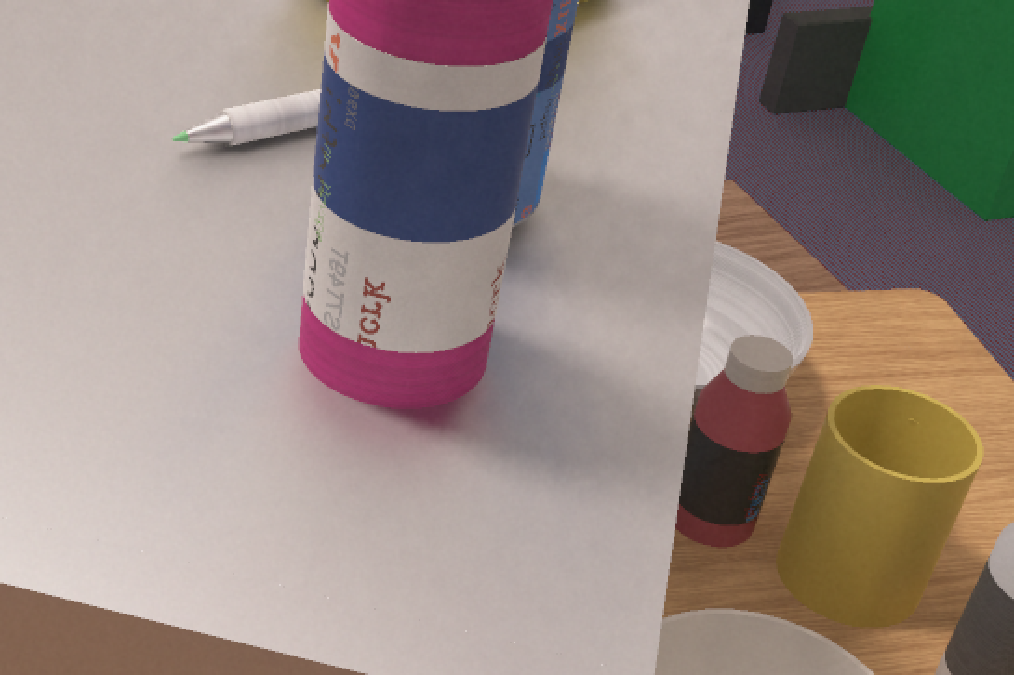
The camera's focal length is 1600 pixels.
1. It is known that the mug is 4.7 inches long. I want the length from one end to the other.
4.7 inches
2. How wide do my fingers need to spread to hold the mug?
approximately 2.8 inches
